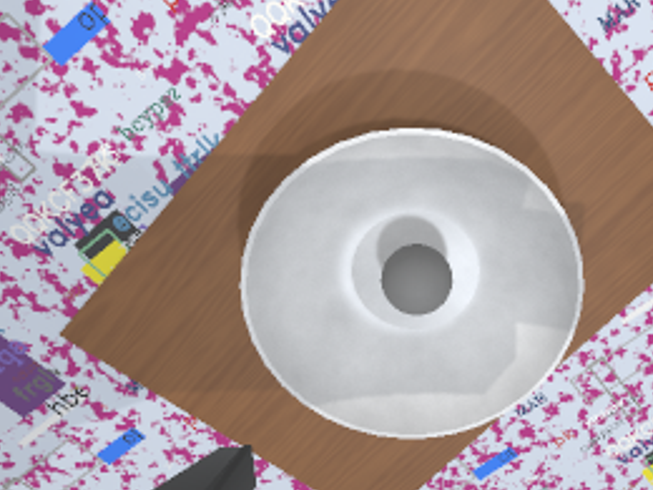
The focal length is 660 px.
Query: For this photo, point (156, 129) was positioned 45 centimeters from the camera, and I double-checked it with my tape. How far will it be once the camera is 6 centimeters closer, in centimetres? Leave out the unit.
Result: 39
